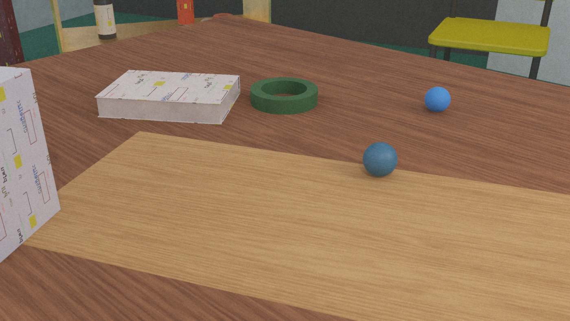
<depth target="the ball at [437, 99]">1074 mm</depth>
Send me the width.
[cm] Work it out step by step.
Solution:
Distance ~ 107.4 cm (from the question)
Opposite edges: (424, 99), (450, 99)
Apparent size = 450 - 424 = 26 px
Focal length ~ 550 px
Physical size = distance * apparent size / focal length = 107.4 * 26 / 550 = 5.1 cm
